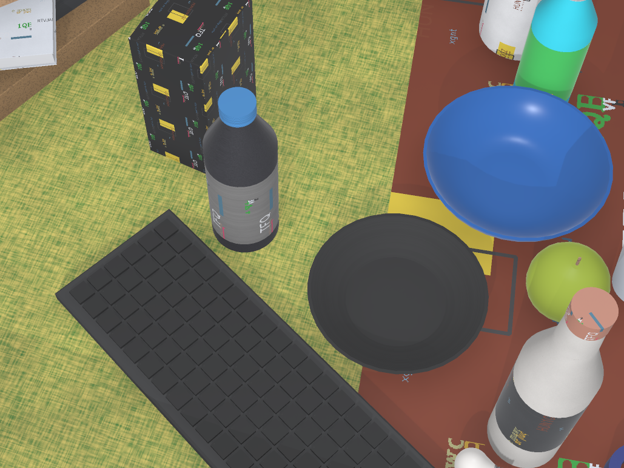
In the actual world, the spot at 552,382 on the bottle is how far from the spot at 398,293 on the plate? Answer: 22.8cm
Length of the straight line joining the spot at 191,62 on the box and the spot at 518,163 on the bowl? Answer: 34.1cm
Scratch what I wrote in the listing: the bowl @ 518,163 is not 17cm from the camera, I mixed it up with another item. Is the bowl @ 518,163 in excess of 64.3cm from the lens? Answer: Yes
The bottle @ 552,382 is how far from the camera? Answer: 70.7cm
